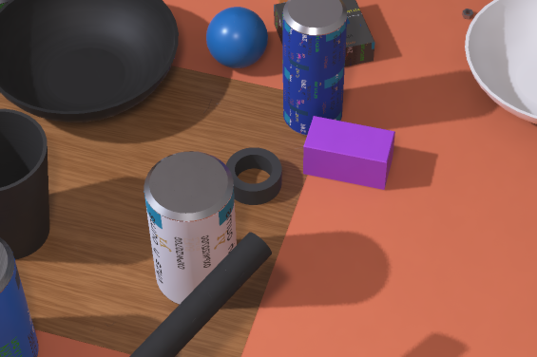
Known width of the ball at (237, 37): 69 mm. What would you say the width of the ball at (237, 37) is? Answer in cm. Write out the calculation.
True size ≈ 6.9 cm, as given
Answer: 6.9 cm
